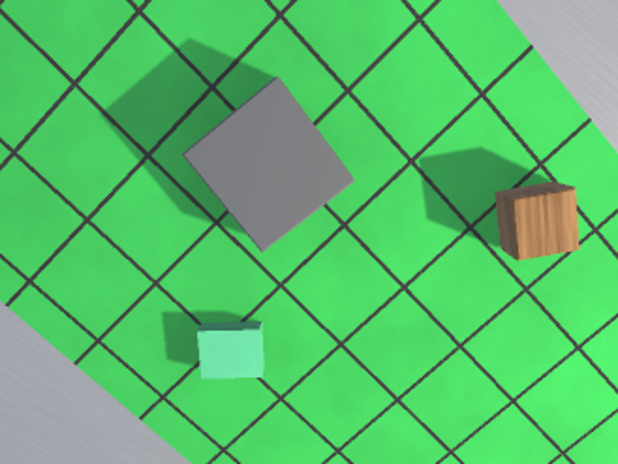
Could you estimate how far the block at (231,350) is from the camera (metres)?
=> 0.327 metres.
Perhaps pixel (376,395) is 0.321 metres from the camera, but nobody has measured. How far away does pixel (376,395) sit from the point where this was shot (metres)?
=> 0.345 metres.
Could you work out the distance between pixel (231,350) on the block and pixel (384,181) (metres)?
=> 0.12 metres.
